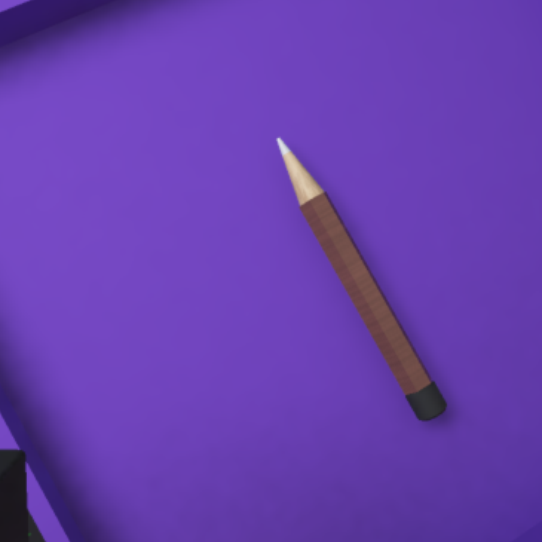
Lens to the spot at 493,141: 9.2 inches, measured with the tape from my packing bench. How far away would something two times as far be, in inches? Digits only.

18.4

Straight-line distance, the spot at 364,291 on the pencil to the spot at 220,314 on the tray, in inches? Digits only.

1.8

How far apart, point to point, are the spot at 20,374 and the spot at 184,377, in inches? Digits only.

1.9

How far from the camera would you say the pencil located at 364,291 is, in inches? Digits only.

8.2

